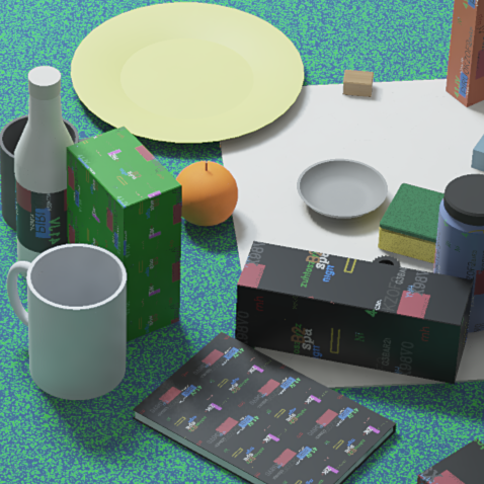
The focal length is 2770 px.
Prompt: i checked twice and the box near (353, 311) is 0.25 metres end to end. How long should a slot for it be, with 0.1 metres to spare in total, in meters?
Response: 0.35 metres.

